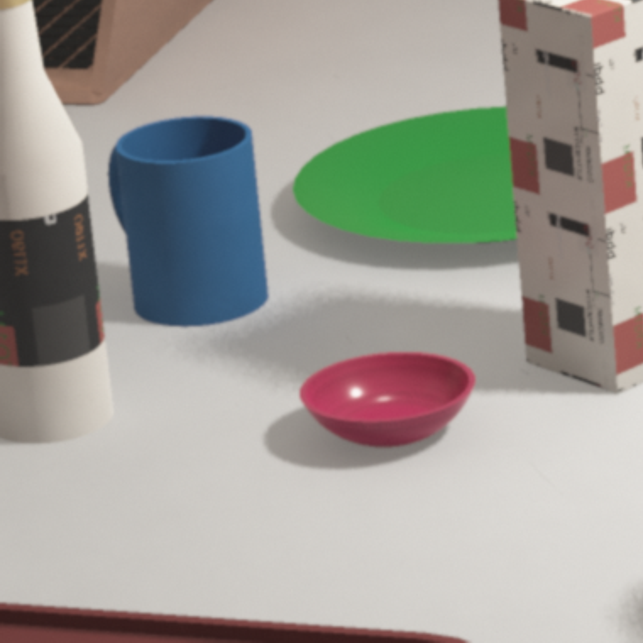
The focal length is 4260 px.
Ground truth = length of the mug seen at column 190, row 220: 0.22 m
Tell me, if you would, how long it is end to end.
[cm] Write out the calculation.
Real span = 22.0 cm (as stated)
Answer: 22.0 cm
